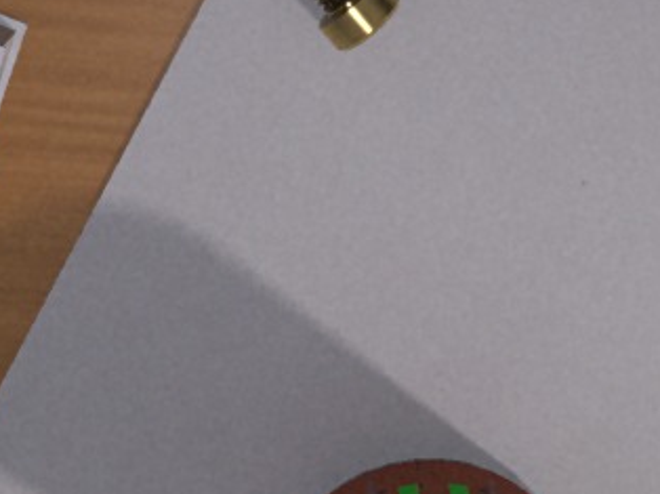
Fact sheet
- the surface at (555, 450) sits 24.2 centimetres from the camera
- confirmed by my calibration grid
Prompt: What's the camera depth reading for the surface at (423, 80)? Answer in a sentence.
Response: Relative to the camera, the surface at (423, 80) sits at a depth of 21.2 centimetres.

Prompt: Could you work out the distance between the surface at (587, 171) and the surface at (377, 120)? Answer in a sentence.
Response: The surface at (587, 171) and the surface at (377, 120) are 3.9 centimetres apart.

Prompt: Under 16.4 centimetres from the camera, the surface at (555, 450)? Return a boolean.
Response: False

